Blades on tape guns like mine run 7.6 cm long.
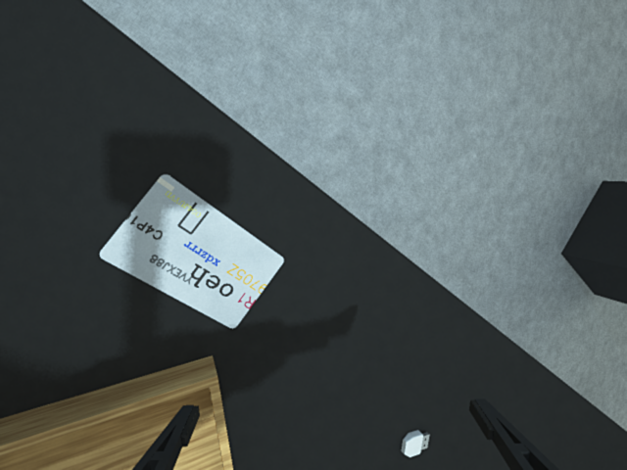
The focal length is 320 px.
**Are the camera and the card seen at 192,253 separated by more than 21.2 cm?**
No

